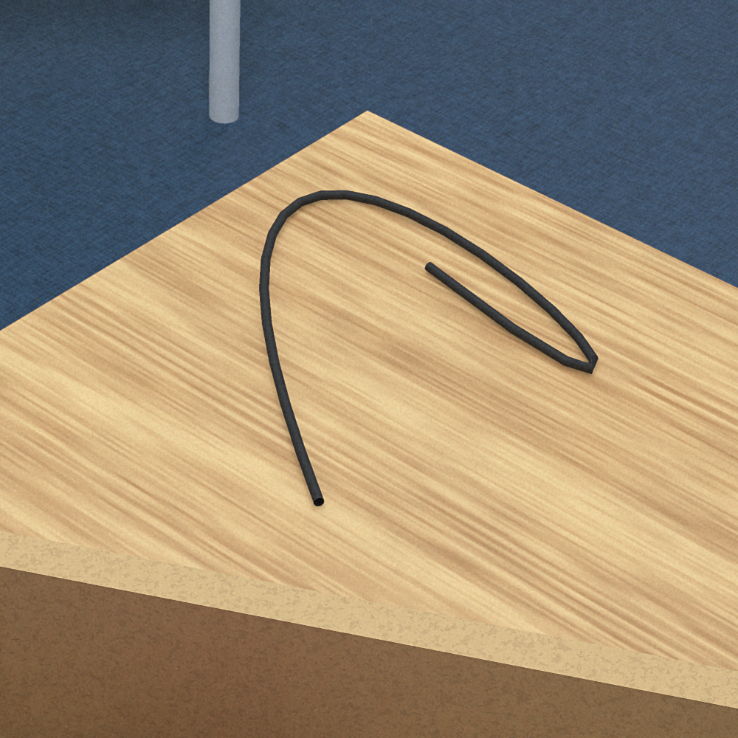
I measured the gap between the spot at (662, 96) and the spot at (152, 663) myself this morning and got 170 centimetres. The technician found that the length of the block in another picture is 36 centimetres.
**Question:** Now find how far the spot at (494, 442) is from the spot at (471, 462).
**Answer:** Straight line: 1.3 centimetres.

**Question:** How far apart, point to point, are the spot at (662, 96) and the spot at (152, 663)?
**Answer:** No need to estimate: it's 170 centimetres.

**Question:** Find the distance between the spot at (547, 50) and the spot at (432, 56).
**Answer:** Straight line: 12.1 centimetres.

